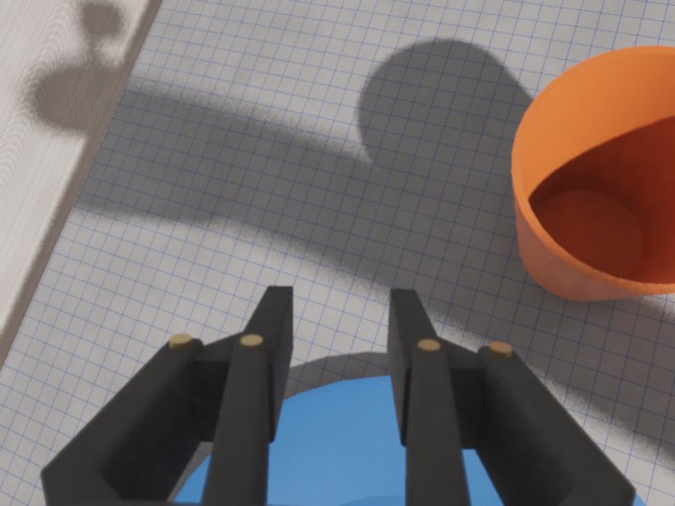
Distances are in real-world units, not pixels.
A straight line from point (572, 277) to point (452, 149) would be 12.9 cm long.
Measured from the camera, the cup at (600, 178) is 25.9 cm away.
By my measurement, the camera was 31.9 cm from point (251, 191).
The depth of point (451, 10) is 31.8 cm.
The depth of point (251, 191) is 31.9 cm.
